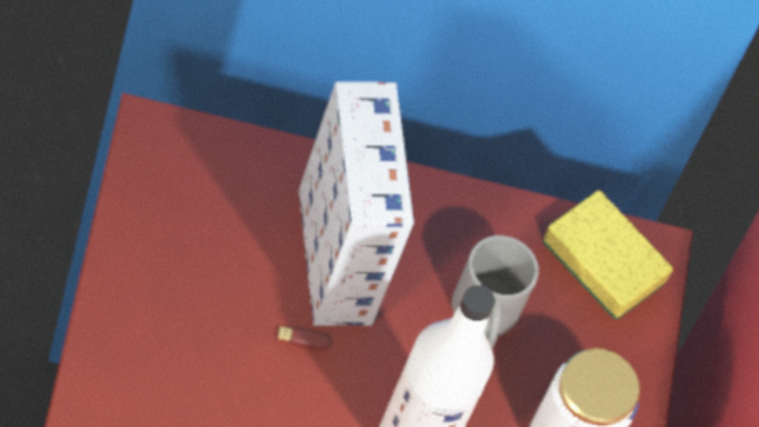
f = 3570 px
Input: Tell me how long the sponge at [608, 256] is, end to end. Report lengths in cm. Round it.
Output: approximately 12 cm
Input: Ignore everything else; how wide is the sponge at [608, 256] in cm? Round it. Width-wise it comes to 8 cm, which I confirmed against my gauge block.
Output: 8 cm
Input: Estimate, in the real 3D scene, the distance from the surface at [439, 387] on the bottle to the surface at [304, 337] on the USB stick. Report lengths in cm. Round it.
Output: approximately 25 cm
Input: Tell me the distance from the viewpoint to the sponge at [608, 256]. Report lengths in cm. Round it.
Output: approximately 368 cm
